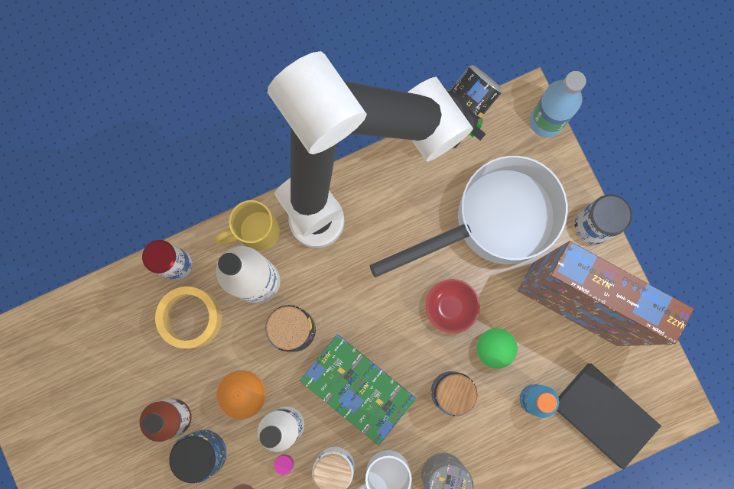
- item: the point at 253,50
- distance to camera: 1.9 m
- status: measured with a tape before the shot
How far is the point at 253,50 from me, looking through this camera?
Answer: 1.9 m.
